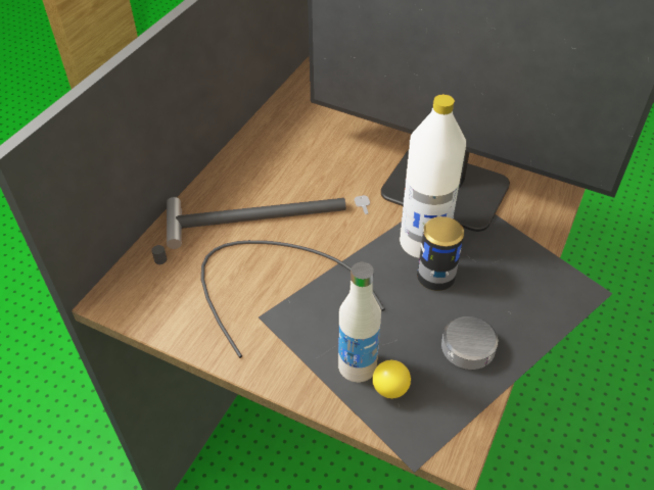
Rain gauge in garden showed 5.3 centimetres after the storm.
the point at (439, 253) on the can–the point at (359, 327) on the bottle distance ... 22.8 centimetres
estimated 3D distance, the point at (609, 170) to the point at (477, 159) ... 32.1 centimetres
